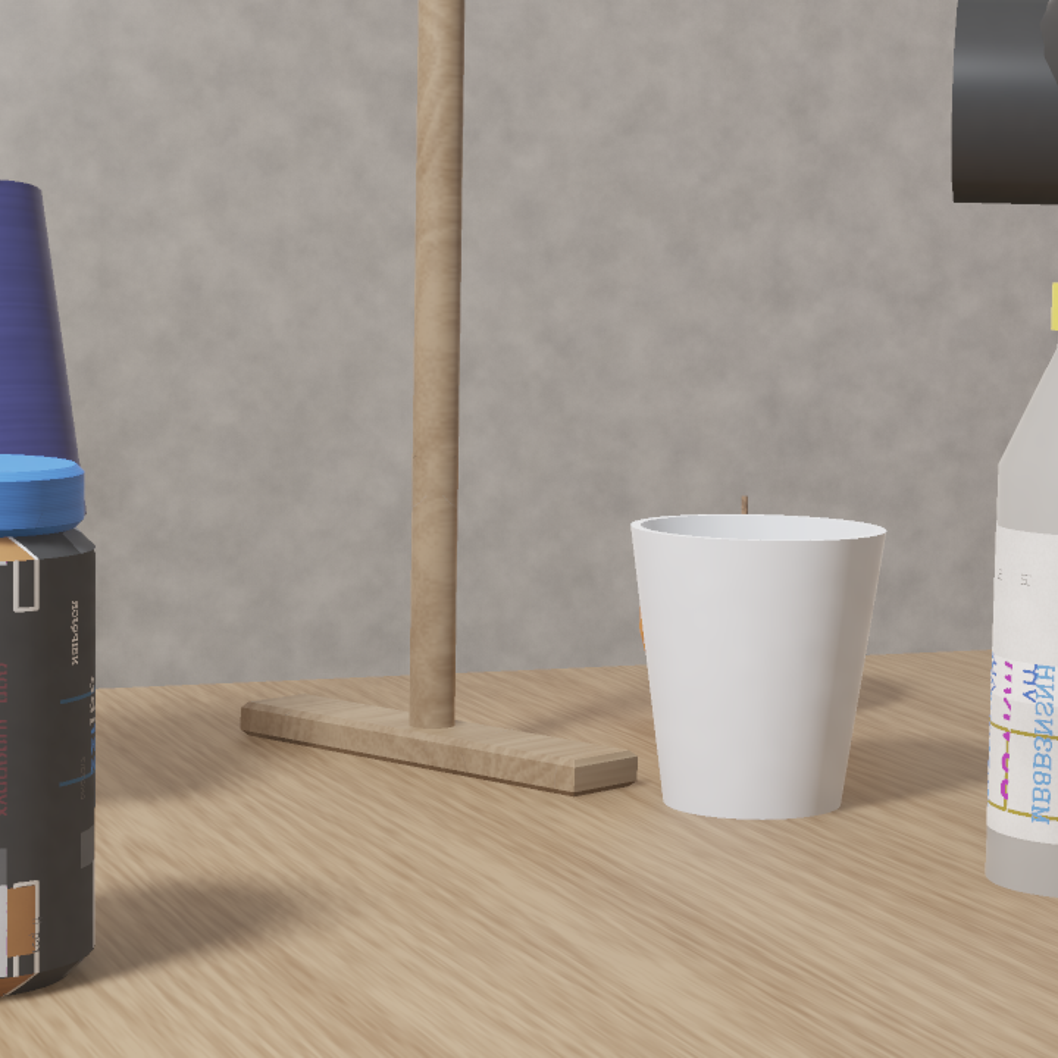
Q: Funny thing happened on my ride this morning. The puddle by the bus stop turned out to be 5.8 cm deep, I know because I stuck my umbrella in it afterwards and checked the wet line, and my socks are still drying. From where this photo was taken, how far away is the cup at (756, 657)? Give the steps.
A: Actual span ≈ 6.7 cm
Endpoints: (648, 667), (863, 667)
Span in the image = 863 − 648 = 215 px
Focal length ≈ 3090 px
Distance = focal length × actual span ÷ span in the image = 3090 × 6.7 ÷ 215 = 96.3 cm
